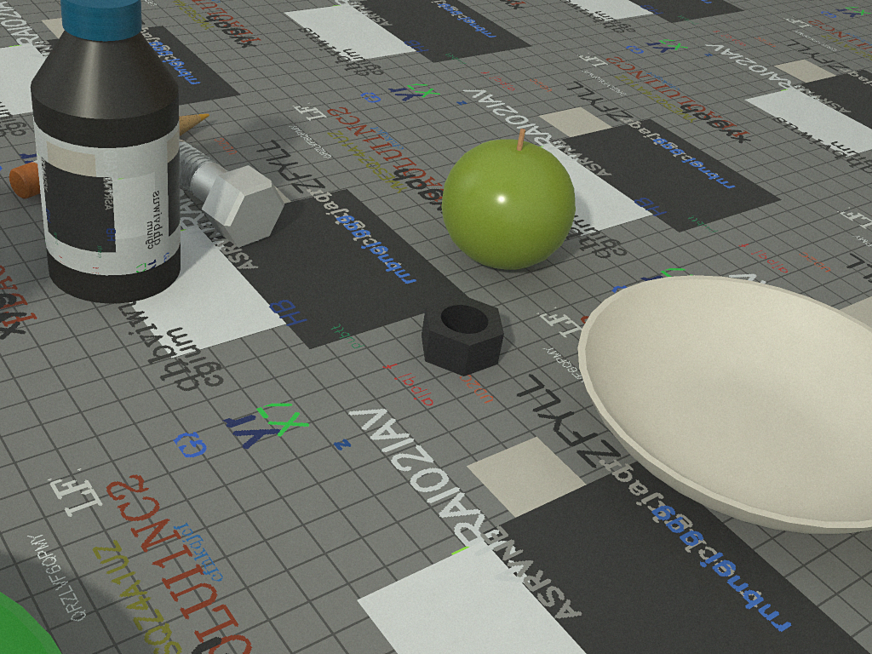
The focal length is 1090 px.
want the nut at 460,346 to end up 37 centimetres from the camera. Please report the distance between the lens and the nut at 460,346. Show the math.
True span ≈ 3.4 cm
Edge pixels: (422, 327), (501, 343)
Span in the image = √((501 - 422)² + (343 - 327)²) = 81 px
Distance = focal length × true span / span in the image = 1090 × 3.4 / 81 = 45.8 cm
